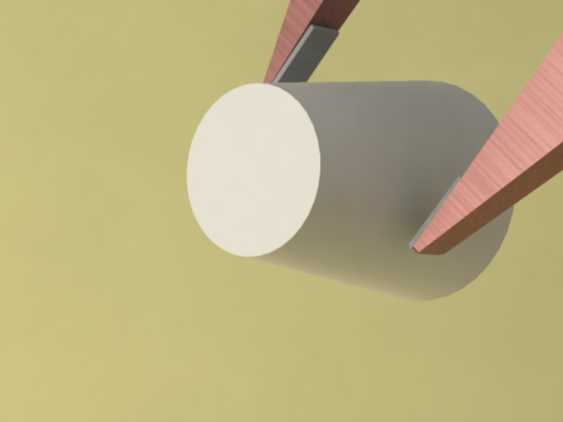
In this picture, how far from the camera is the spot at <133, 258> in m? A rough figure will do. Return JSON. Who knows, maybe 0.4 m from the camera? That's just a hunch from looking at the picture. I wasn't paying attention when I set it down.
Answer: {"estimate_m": 0.71}
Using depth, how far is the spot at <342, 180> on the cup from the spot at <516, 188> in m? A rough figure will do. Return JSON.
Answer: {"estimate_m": 0.05}
